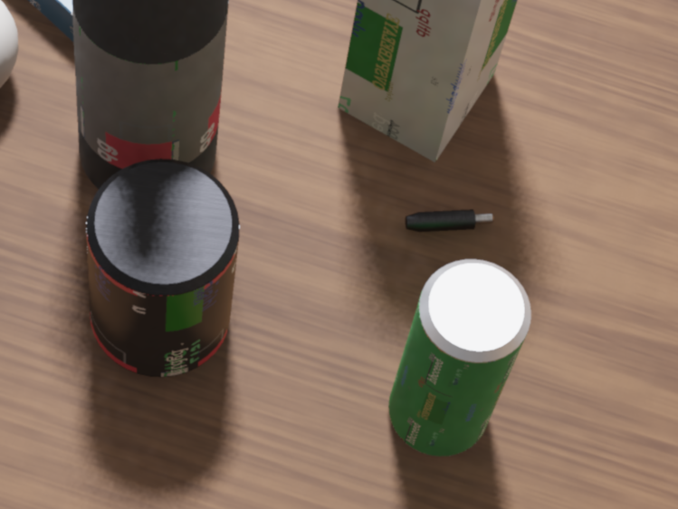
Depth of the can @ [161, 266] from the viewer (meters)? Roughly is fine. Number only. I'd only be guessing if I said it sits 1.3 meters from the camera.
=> 0.97
